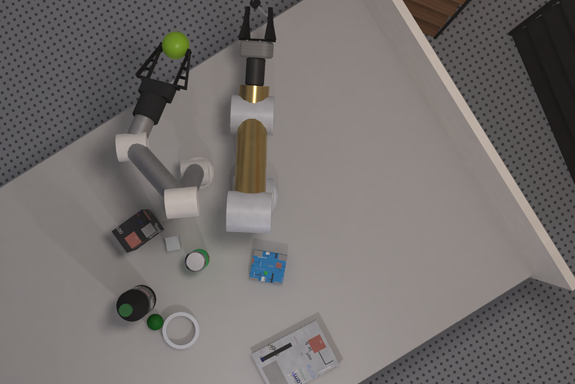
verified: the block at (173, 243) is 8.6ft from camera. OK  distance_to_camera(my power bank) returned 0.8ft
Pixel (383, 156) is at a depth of 8.7ft.
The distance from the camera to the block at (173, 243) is 8.6ft.
